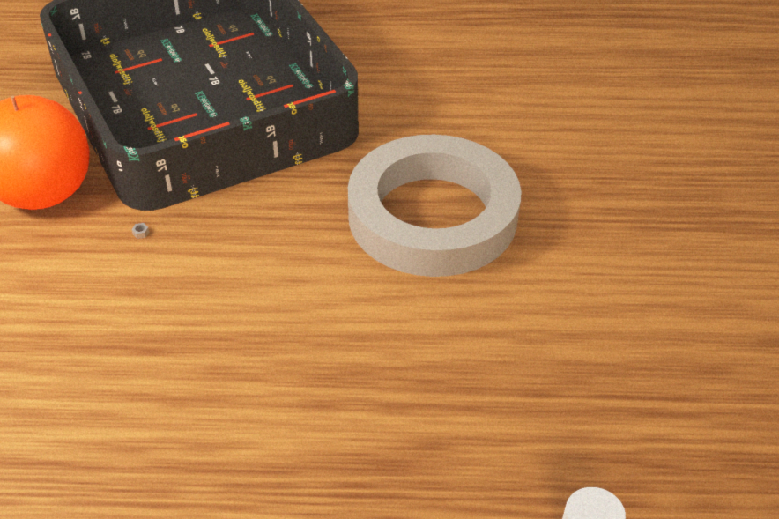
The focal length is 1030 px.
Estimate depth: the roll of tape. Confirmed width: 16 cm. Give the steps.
Actual span = 16.0 cm (as stated)
Opposite edges: (348, 205), (519, 205)
Apparent span = 519 - 348 = 171 px
Depth = focal length * actual span / apparent span = 1030 * 16.0 / 171 = 96.4 cm
